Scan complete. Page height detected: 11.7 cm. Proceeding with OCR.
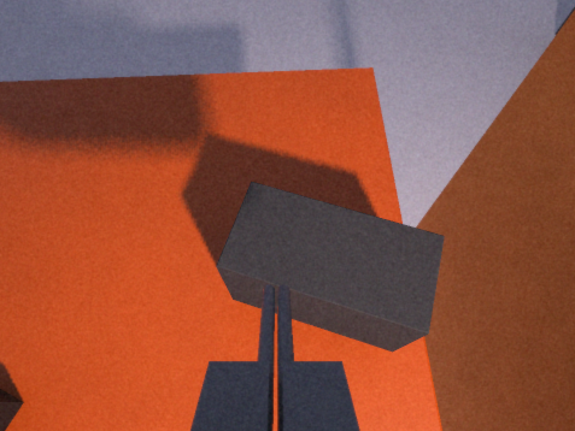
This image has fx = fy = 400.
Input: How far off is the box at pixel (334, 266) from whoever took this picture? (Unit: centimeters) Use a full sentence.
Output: The distance between the lens and the box at pixel (334, 266) is 24.7 cm.
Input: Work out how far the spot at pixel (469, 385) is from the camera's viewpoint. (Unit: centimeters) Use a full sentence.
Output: The distance from the camera to the spot at pixel (469, 385) is 66.7 cm.
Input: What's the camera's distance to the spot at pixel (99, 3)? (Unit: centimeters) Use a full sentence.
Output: The camera sees the spot at pixel (99, 3) at a depth of 162.7 cm.
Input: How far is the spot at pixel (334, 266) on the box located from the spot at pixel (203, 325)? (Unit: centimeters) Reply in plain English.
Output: Straight-line distance, the spot at pixel (334, 266) on the box to the spot at pixel (203, 325): 13.2 cm.
